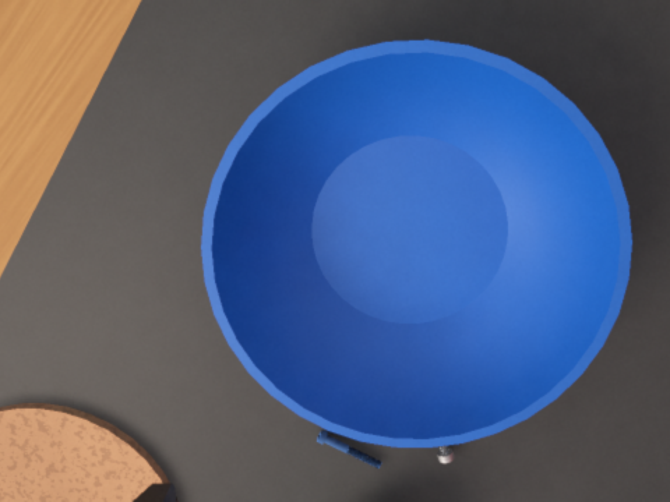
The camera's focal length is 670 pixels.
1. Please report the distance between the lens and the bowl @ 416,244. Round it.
About 22 cm
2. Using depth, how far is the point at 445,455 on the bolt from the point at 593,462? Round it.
About 5 cm
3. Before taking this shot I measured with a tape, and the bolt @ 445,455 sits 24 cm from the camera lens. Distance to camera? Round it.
24 cm
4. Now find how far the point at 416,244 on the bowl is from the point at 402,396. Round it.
About 5 cm
